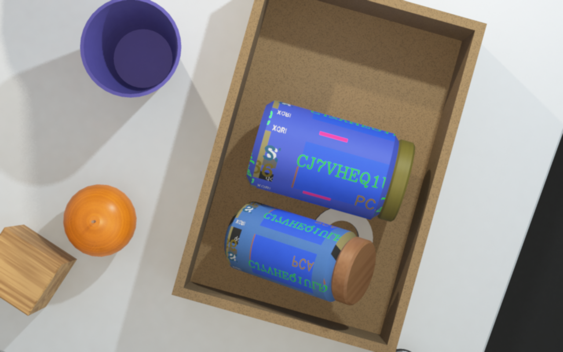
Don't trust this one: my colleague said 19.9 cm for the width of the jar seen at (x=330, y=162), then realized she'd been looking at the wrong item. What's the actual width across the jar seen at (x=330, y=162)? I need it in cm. 7.8 cm
